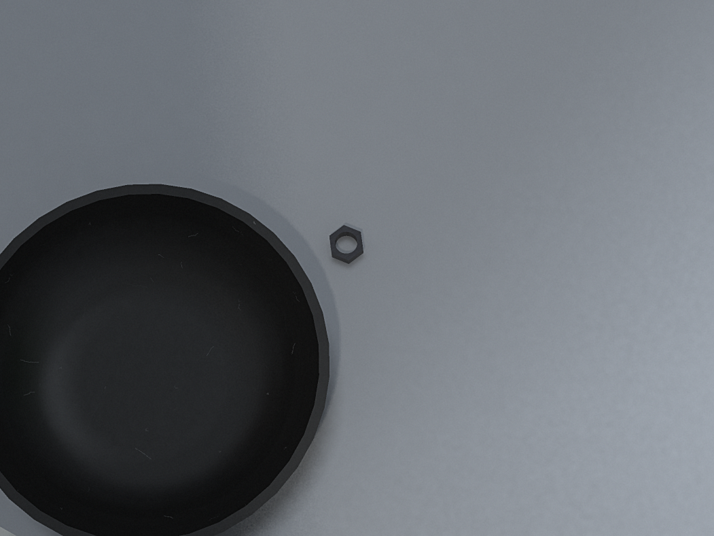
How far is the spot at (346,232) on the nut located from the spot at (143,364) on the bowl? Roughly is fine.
7 cm
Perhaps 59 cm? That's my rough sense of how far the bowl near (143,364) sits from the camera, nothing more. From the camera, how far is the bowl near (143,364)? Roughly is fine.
60 cm
